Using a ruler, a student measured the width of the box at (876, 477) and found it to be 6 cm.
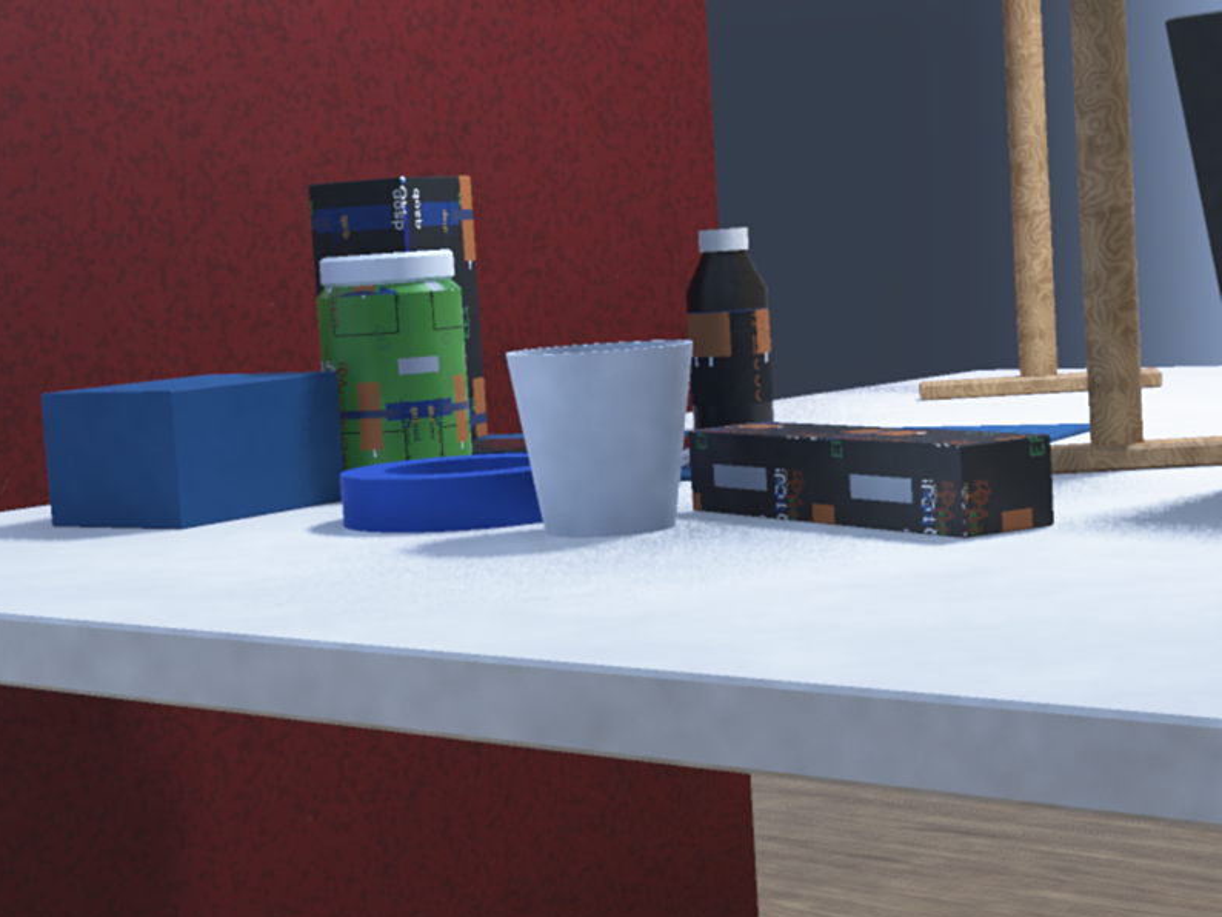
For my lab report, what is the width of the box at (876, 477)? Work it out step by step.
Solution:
Real size = 6.0 cm (your figure)
No estimate is needed, so the answer is 6.0 cm.
